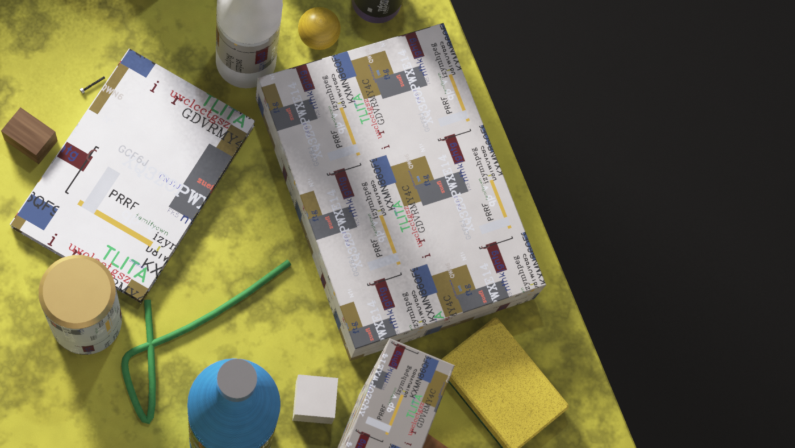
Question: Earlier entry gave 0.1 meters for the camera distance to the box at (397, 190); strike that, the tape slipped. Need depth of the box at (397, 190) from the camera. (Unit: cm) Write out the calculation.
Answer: Actual size: about 28.3 cm
Edge pixels: (350, 50), (449, 327)
Size in pixels = sqrt((449 - 350)^2 + (327 - 50)^2) = 294 px
Focal length: about 1600 px
Distance from the camera = focal length * actual size / size in pixels = 1600 * 28.3 / 294 = 154.0 cm
